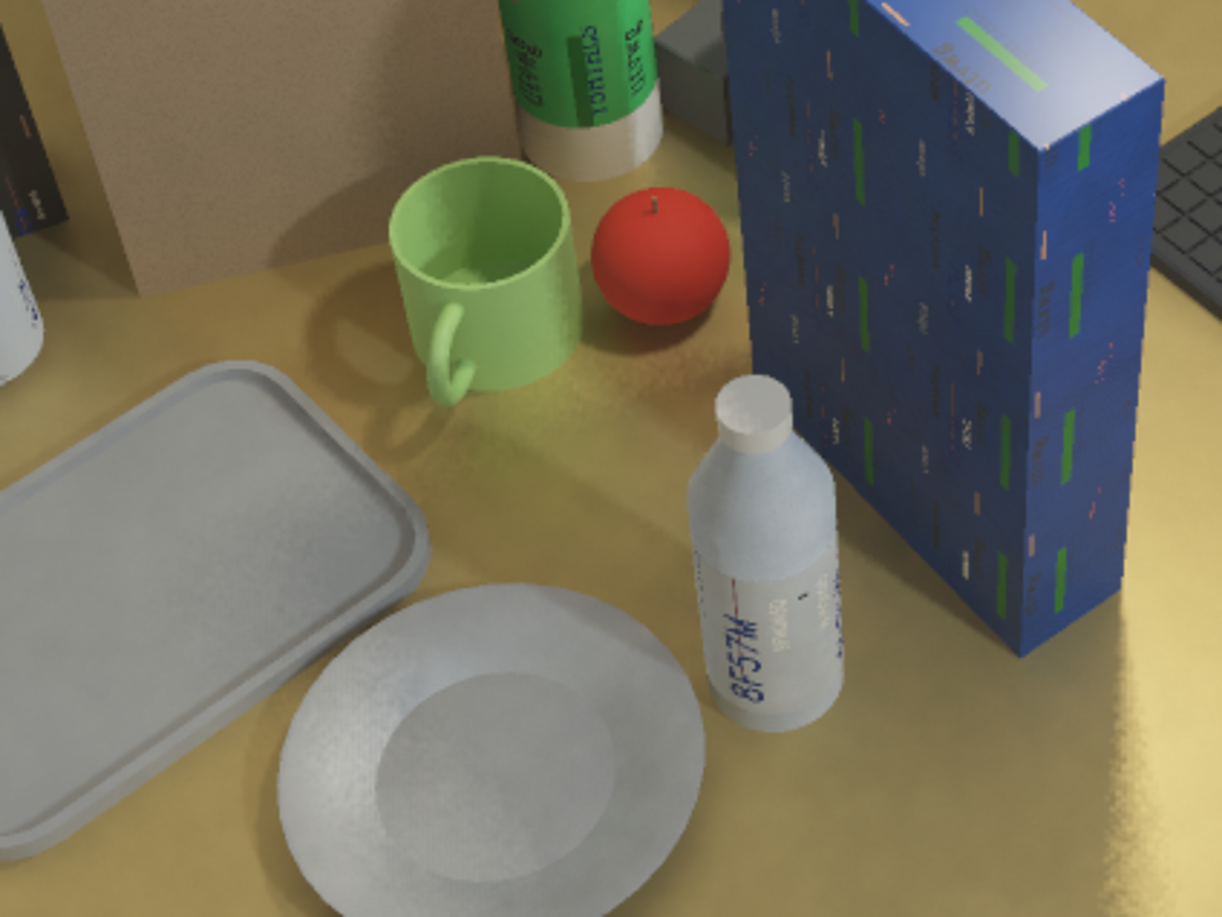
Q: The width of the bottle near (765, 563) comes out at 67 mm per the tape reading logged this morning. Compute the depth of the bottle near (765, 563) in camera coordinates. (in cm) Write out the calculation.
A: Actual size ≈ 6.7 cm (your figure)
Edges: (693, 557), (837, 549)
Size in pixels = sqrt((837 - 693)^2 + (557 - 549)^2) = 144 px
Focal length ≈ 2710 px
Distance from the camera = focal length * actual size / size in pixels = 2710 * 6.7 / 144 = 126.1 cm
